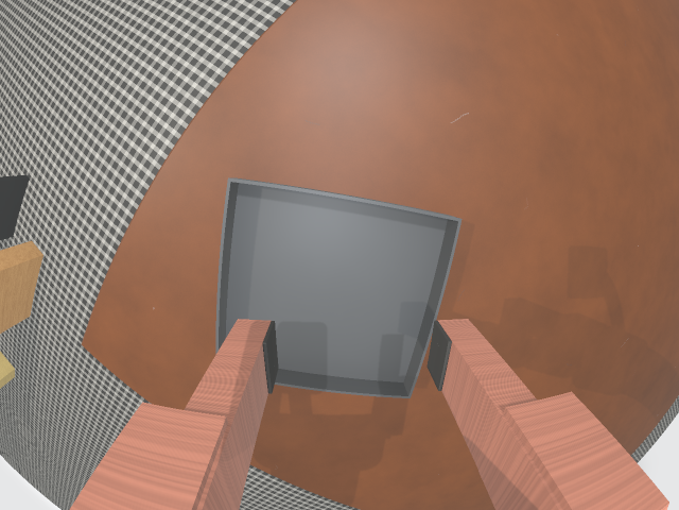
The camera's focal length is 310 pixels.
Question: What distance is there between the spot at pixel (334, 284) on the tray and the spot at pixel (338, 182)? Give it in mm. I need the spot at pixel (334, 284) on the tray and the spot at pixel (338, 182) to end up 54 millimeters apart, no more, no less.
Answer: I'd say 70 millimeters.

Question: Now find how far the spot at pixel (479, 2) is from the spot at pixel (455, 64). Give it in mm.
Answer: It comes to 68 millimeters.

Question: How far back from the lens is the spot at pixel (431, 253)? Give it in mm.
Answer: Close to 214 millimeters.

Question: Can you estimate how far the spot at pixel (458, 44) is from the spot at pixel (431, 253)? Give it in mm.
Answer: About 159 millimeters, straight-line.

